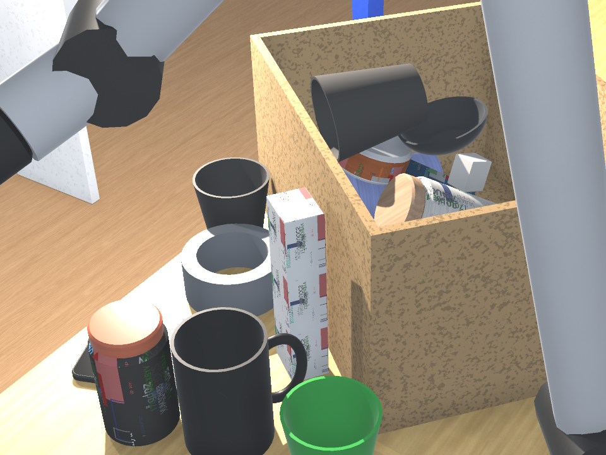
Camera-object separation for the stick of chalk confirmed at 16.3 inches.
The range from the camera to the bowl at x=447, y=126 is 42.1 inches.
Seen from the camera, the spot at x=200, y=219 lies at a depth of 105.3 inches.
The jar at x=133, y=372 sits 31.3 inches from the camera.
